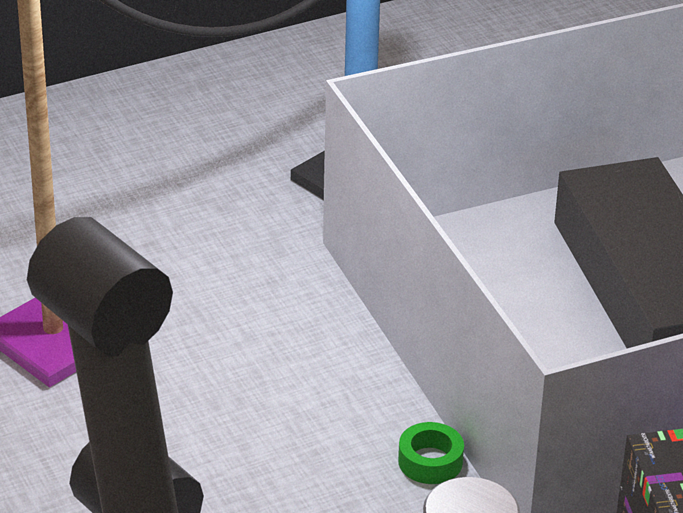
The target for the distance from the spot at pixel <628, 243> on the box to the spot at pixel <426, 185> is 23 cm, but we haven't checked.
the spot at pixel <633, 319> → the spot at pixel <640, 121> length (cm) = 27
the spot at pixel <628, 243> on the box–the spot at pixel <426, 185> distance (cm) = 20
